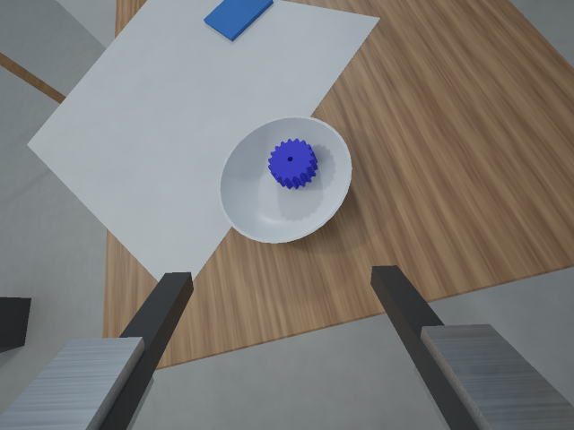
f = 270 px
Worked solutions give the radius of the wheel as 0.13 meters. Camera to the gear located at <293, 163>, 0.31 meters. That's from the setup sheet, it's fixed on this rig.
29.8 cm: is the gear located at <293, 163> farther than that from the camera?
Yes
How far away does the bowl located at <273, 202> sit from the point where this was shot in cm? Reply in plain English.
The distance from the camera to the bowl located at <273, 202> is 33.4 cm.
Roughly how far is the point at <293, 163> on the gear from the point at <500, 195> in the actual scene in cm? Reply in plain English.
The distance from the point at <293, 163> on the gear to the point at <500, 195> is 21.2 cm.
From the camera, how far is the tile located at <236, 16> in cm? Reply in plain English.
In camera coordinates, the tile located at <236, 16> has a depth of 47.6 cm.
